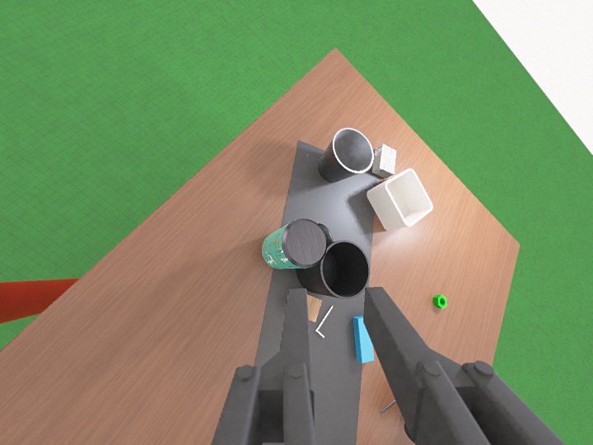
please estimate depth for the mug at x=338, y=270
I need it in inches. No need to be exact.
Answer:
17 in
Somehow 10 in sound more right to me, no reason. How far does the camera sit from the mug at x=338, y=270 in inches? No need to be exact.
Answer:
17 in
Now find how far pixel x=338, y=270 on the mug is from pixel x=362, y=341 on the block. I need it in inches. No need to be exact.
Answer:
5 in
